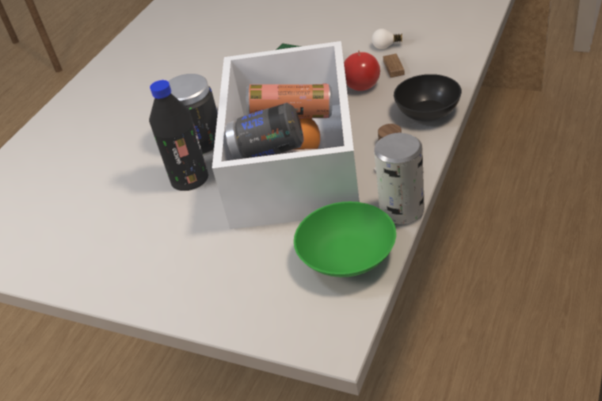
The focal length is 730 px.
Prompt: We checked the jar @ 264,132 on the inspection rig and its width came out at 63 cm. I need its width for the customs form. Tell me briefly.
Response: About 63 millimeters, going by the photo. Is 63 cm a typo?

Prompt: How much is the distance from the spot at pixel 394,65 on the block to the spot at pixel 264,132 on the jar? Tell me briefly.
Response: My estimate is 413 millimeters.

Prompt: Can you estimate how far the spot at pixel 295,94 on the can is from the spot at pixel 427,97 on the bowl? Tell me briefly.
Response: My estimate is 269 millimeters.

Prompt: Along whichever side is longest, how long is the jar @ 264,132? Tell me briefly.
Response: Maybe 109 millimeters.

